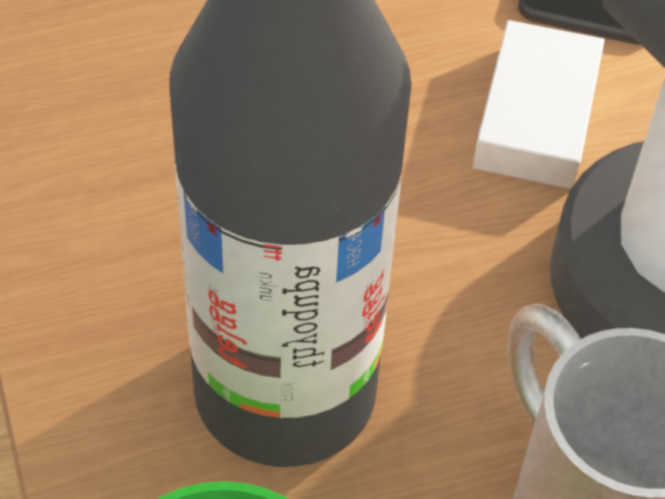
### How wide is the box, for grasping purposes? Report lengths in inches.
1.8

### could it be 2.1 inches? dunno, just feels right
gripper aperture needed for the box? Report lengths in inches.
1.8

